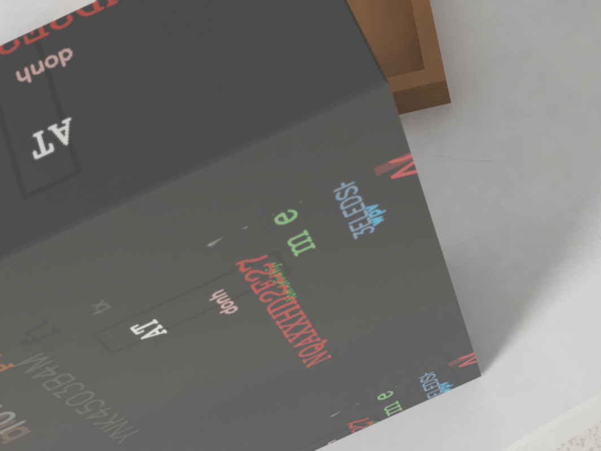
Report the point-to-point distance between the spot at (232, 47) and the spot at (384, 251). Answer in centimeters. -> 8.3
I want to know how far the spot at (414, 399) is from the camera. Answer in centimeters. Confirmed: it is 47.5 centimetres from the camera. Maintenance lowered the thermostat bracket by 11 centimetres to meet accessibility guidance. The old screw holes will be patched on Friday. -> 47.5
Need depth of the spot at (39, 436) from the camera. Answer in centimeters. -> 38.2
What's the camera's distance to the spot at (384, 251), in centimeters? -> 36.1
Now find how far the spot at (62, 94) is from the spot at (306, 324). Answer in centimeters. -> 11.8
